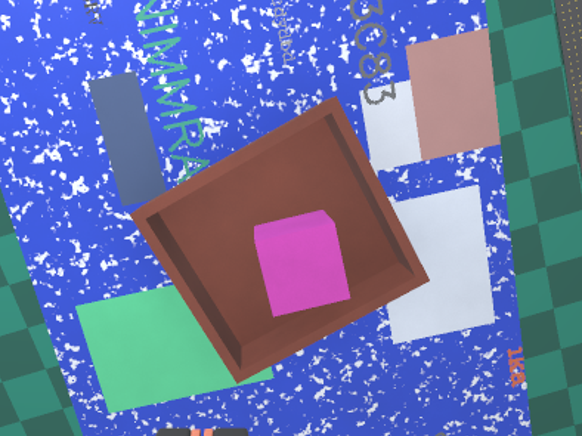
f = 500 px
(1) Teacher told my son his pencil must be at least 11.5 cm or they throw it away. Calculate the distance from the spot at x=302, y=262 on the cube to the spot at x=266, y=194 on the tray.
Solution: 5.4 cm
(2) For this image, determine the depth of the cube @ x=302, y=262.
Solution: 26.2 cm
